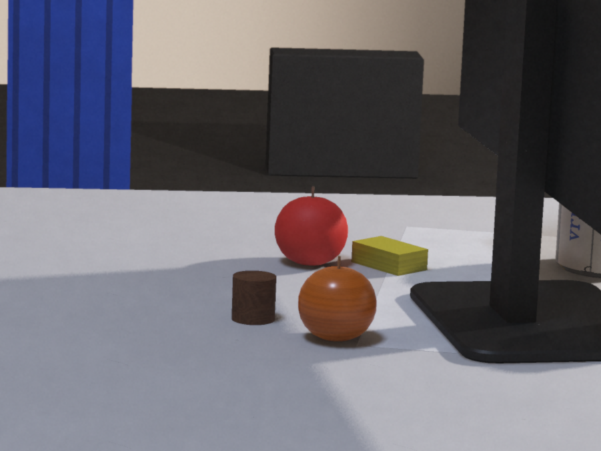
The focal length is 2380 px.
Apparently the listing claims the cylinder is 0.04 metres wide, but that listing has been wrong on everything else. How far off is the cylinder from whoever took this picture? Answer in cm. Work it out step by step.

Actual size ≈ 3.6 cm
Edge pixels: (232, 297), (275, 298)
Apparent size = √((275 − 232)² + (298 − 297)²) = 43 px
Depth = focal length × actual size / apparent size = 2380 × 3.6 / 43 = 199.3 cm
